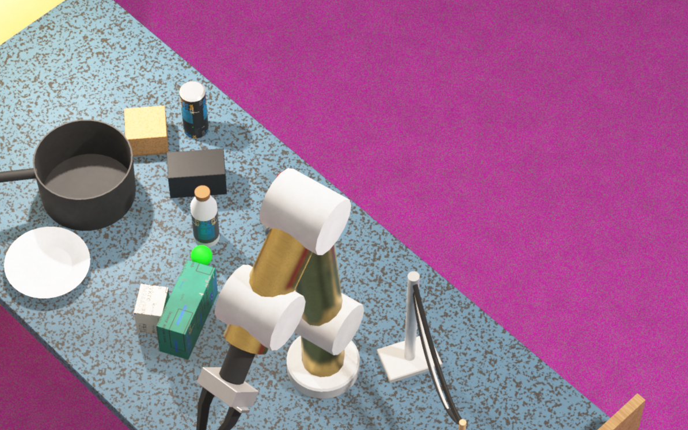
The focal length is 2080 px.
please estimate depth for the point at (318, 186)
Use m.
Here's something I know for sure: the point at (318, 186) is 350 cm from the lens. 3.5
